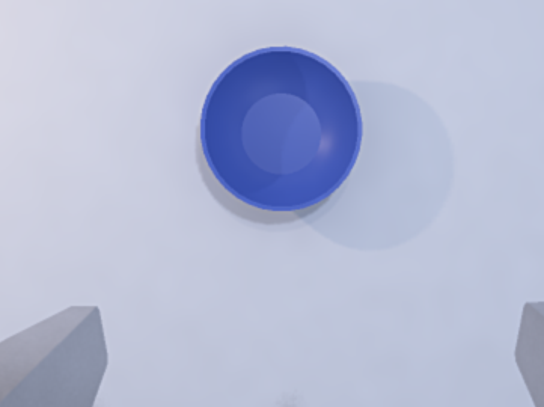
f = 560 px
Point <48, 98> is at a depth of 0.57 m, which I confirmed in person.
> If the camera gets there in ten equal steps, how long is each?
0.057 m.
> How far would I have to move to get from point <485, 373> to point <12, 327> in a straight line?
Around 0.494 m.
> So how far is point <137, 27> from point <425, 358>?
Around 0.442 m.
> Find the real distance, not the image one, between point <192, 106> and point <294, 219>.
Around 0.151 m.
